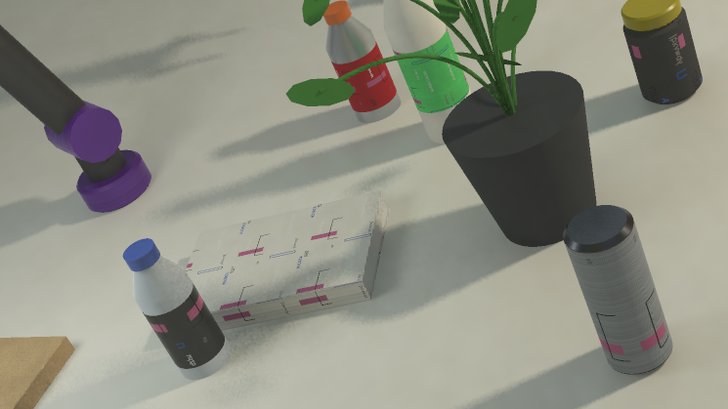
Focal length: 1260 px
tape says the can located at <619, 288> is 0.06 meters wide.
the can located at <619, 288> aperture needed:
0.06 meters
